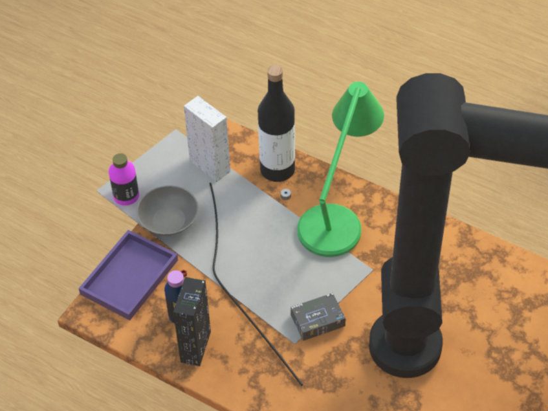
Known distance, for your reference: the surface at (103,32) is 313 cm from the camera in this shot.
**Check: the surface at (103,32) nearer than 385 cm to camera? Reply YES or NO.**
YES

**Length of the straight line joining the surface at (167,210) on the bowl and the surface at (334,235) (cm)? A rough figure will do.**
It comes to 28 cm.

